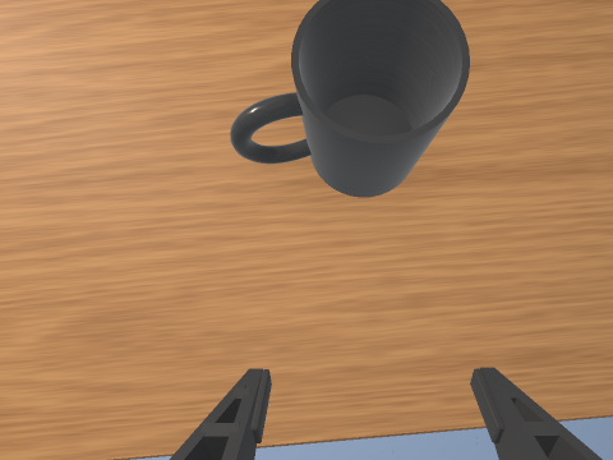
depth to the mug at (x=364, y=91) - 0.219 metres
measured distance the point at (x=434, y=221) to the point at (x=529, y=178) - 0.067 metres
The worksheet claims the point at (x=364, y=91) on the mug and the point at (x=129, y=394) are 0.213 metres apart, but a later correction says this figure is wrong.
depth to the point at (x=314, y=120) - 0.138 metres
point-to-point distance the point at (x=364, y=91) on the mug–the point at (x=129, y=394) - 0.233 metres
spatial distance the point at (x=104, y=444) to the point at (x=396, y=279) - 0.196 metres
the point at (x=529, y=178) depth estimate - 0.21 metres
